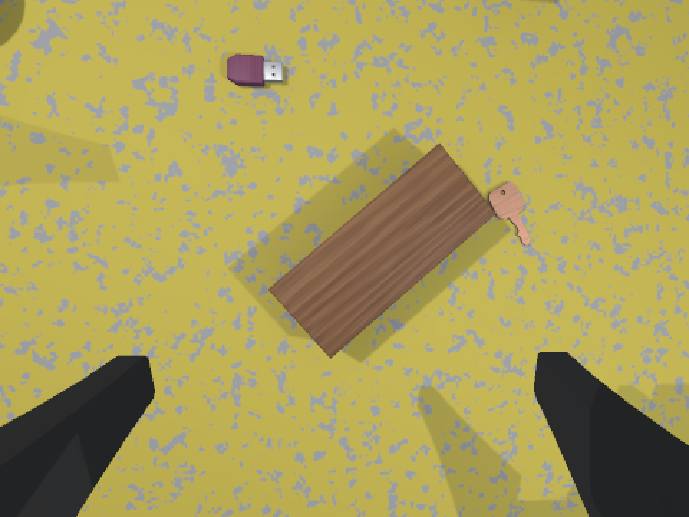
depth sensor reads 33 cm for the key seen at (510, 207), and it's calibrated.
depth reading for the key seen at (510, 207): 33 cm
